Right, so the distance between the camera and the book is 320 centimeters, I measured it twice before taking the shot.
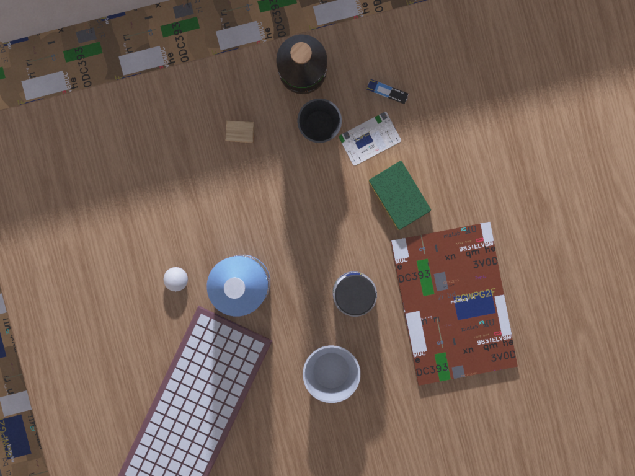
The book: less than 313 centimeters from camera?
No.
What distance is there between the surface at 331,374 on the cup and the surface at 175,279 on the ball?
I get 31 centimeters.
